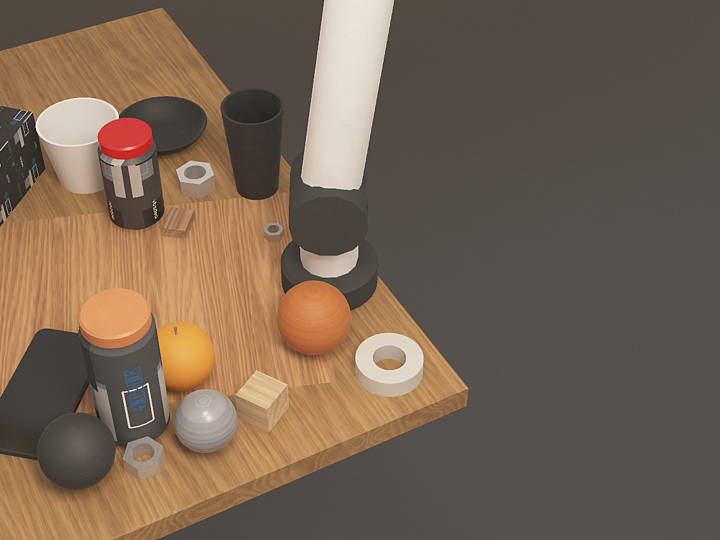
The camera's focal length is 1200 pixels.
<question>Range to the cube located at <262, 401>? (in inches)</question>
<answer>42.5 inches</answer>
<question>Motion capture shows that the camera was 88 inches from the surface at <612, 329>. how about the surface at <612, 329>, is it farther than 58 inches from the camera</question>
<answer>yes</answer>
